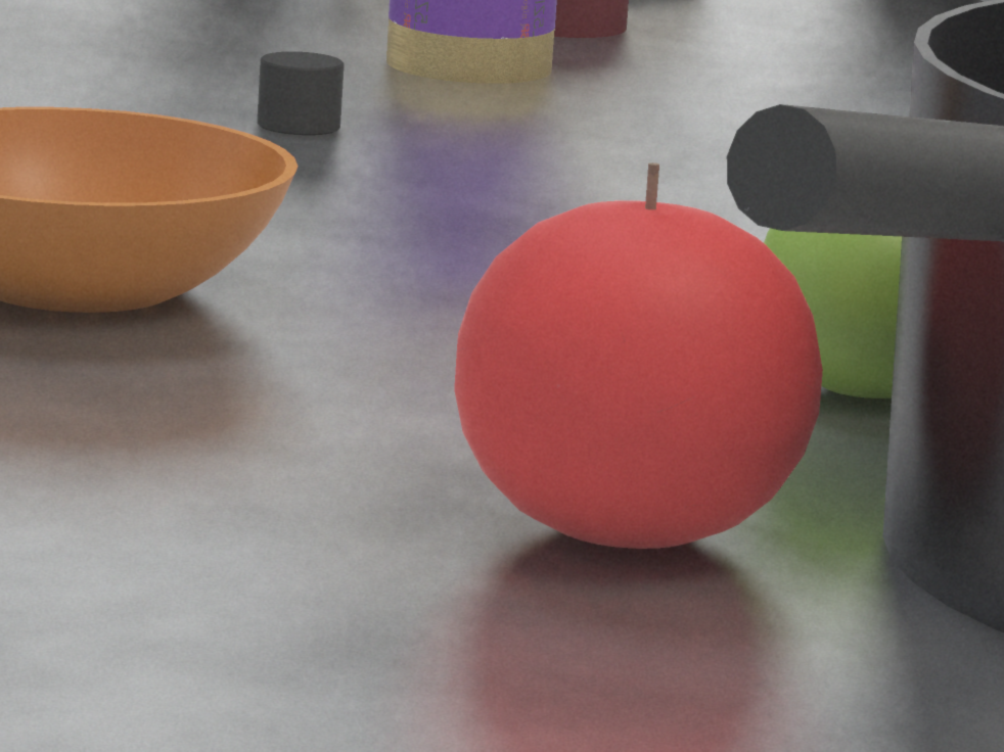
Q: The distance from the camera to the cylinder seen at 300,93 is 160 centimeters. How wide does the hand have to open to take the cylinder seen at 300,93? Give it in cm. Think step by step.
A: Distance from the camera = 160.0 cm (your figure)
Opposite edges: (259, 91), (342, 95)
Size in the image = √((342 − 259)² + (95 − 91)²) = 83 px
Focal length ≈ 4640 px
Real size = distance from the camera × size in the image ÷ focal length = 160.0 × 83 ÷ 4640 = 2.9 cm
